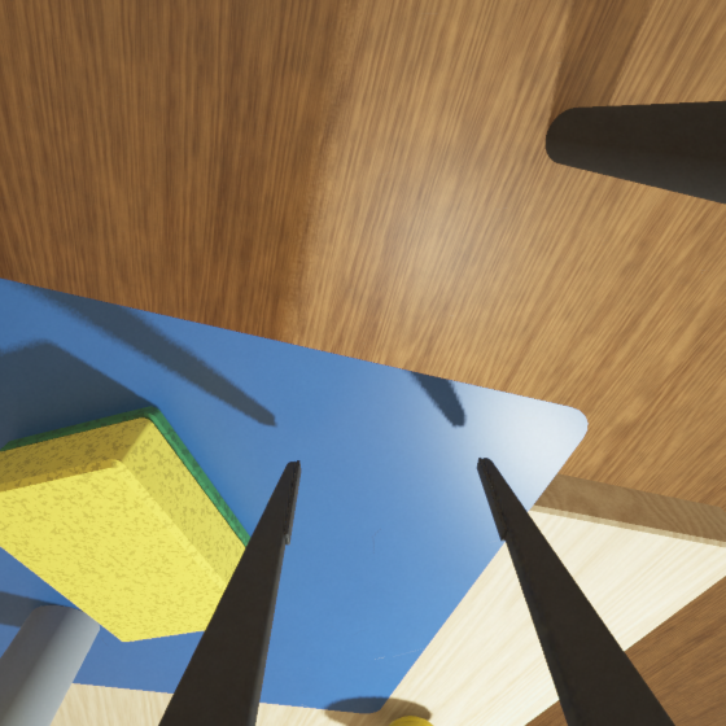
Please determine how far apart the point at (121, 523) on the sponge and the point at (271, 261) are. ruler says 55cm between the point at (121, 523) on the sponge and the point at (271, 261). 55cm
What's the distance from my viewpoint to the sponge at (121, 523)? 10.6cm
